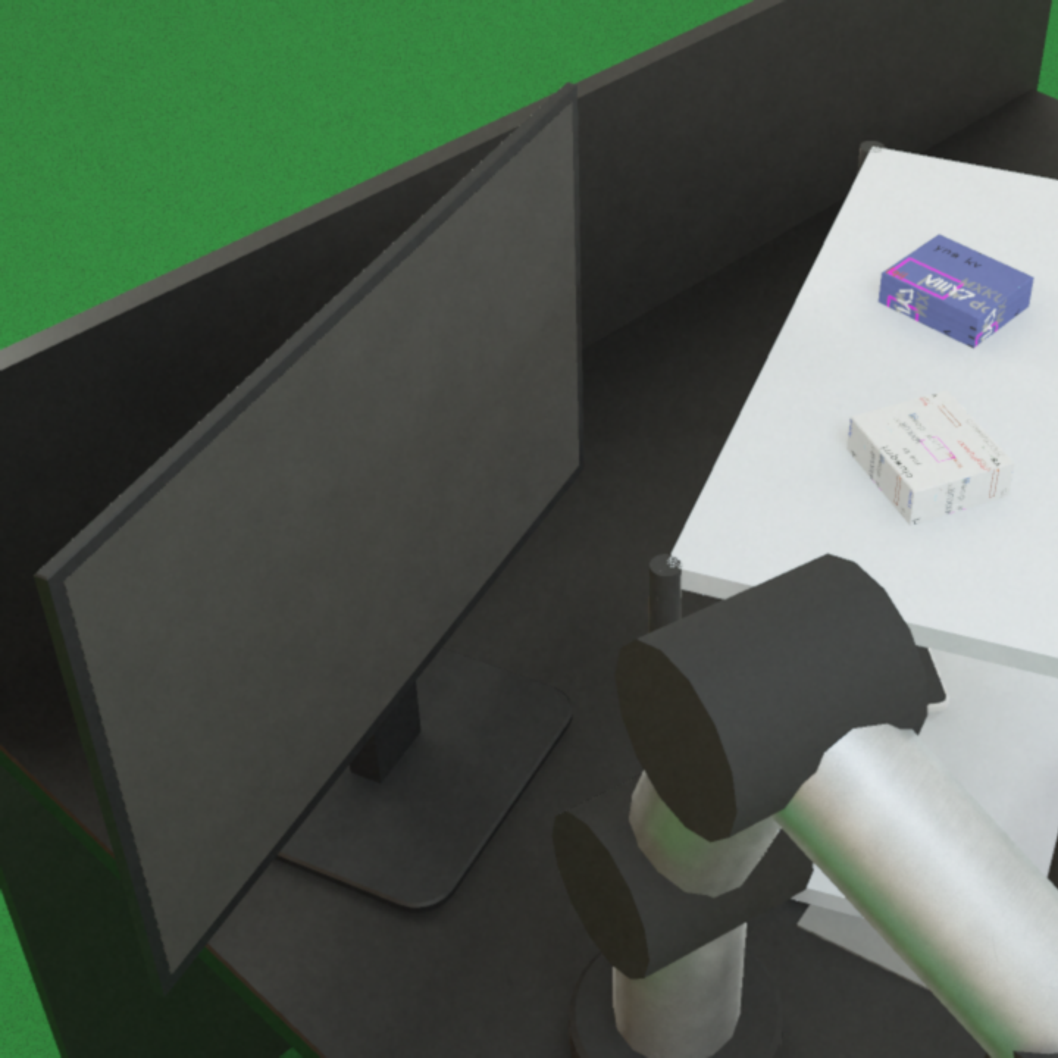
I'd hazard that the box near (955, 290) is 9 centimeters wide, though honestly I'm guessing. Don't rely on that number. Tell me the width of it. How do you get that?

Distance from the camera ≈ 126.7 cm
Edge pixels: (898, 262), (1013, 317)
Size in pixels = sqrt((1013 - 898)^2 + (317 - 262)^2) = 127 px
Focal length ≈ 1840 px
True size = distance from the camera * size in pixels / focal length = 126.7 * 127 / 1840 = 8.7 cm
